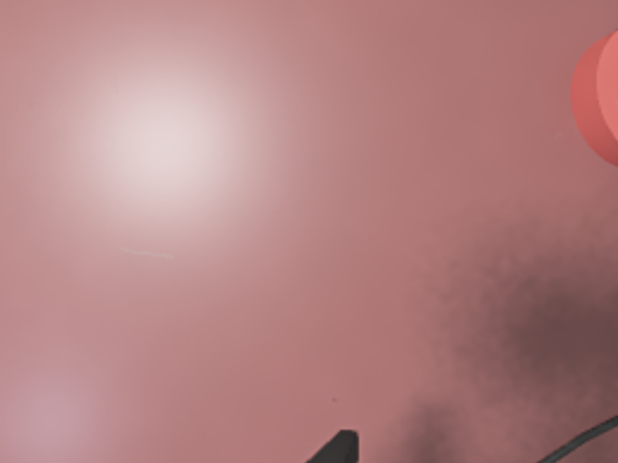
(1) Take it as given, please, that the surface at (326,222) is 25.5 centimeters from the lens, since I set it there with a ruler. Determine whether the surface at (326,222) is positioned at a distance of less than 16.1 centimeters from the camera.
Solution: Nope.
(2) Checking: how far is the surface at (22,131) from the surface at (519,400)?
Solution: ~25.9 centimeters.
